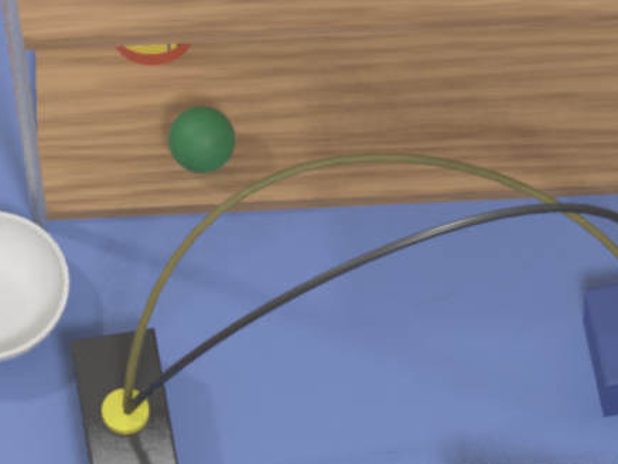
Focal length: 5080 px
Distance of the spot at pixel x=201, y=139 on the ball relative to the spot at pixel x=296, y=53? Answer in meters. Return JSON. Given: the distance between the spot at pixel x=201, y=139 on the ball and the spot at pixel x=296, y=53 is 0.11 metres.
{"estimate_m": 0.11}
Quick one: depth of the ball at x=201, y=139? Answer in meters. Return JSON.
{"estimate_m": 3.17}
